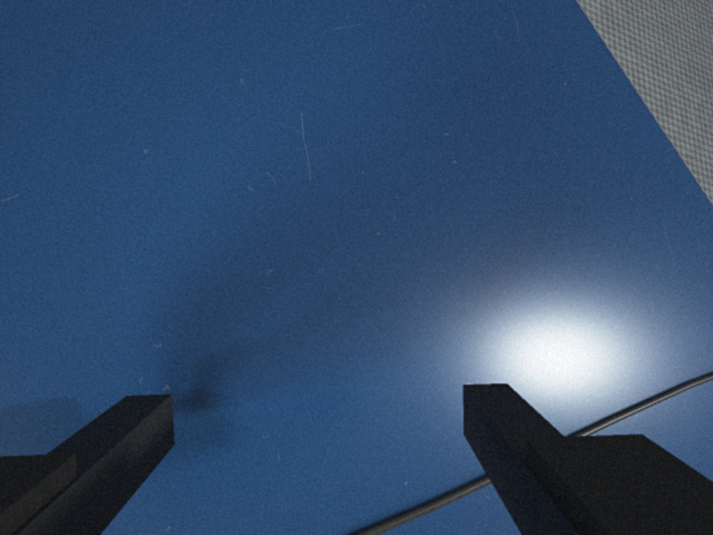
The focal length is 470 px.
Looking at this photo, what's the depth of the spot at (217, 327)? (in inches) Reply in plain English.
The camera depth at the spot at (217, 327) is 6.5in.
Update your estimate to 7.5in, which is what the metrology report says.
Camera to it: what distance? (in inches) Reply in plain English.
The spot at (217, 327) has a depth from the camera of 7.5in.
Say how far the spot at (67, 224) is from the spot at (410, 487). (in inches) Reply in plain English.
The spot at (67, 224) and the spot at (410, 487) are 7.1in apart.
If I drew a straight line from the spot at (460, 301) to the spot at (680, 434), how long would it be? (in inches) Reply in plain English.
Taking depth into account, the spot at (460, 301) and the spot at (680, 434) are 6.8in apart.
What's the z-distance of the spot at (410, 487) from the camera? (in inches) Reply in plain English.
The distance between the lens and the spot at (410, 487) is 8.2in.
